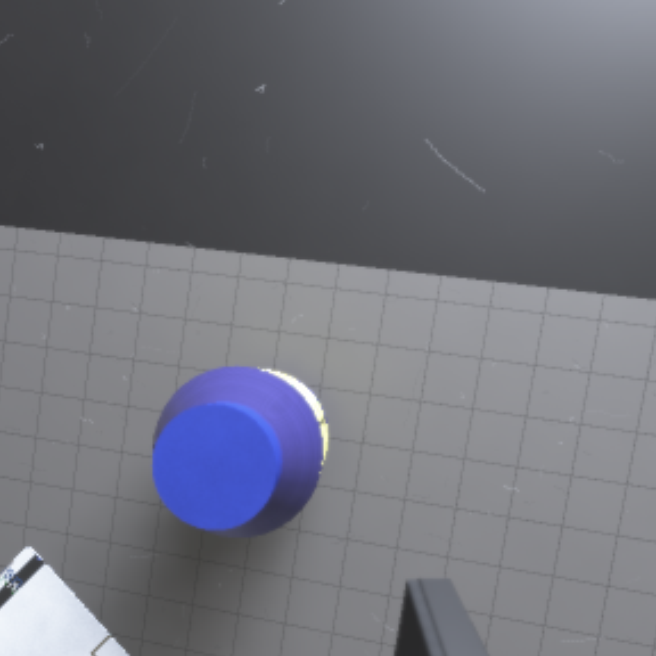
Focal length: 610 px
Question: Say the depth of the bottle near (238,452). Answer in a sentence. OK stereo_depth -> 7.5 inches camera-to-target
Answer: Along the camera's viewing axis, the bottle near (238,452) is 7.5 inches out.

